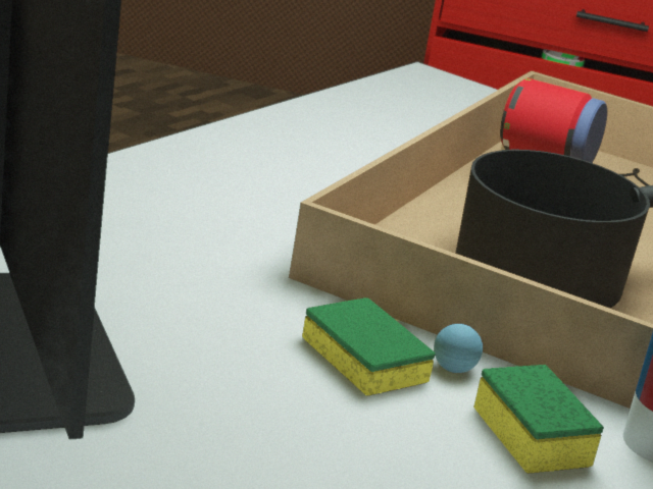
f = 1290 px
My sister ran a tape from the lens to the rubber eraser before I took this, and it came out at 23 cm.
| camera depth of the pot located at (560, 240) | 114 cm |
